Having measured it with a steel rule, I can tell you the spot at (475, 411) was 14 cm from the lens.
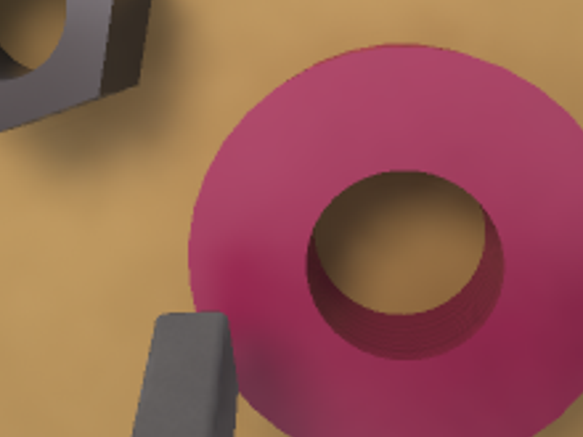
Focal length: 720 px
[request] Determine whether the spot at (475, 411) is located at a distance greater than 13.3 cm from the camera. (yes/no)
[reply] yes
